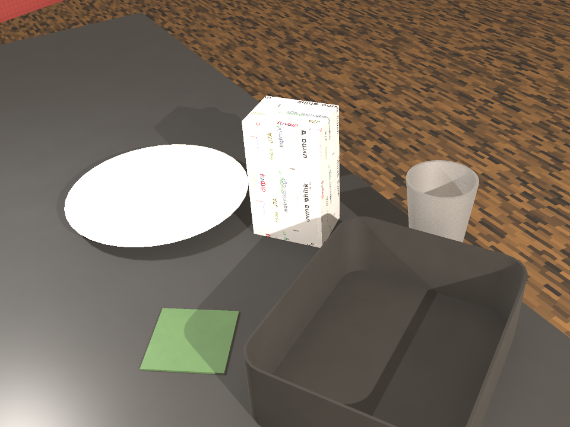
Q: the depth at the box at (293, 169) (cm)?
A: Roughly 72.9 cm
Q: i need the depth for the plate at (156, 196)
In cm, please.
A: Roughly 88.9 cm
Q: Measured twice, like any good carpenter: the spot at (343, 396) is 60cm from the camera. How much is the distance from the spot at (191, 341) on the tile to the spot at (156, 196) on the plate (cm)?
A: Roughly 28.6 cm
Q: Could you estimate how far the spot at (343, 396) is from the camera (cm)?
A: 60 cm
